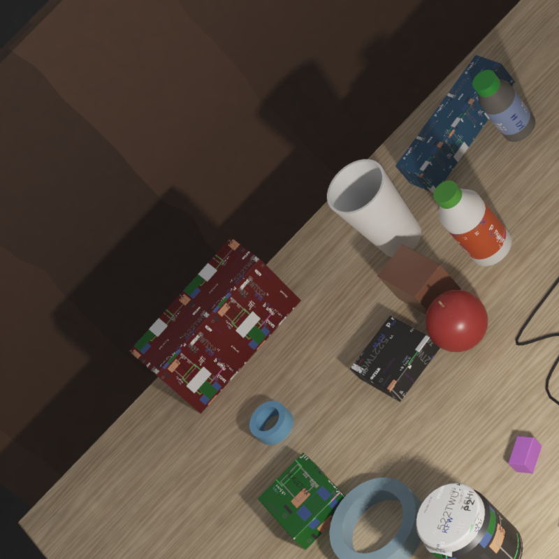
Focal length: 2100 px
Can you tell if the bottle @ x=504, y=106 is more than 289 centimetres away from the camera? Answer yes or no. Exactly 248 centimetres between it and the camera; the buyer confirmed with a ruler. no
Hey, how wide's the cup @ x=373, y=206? around 7 centimetres
